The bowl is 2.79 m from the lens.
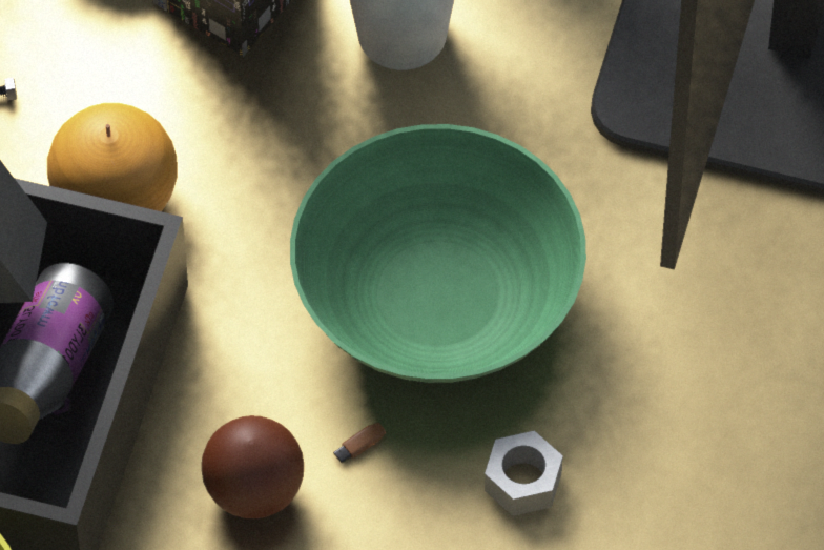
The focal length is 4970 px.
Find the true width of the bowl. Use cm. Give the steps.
Distance ≈ 279.0 cm (as stated)
Edges: (341, 155), (534, 347)
Apparent size = √((534 − 341)² + (347 − 155)²) = 272 px
Actual size = distance × apparent size / focal length = 279.0 × 272 / 4970 = 15.3 cm
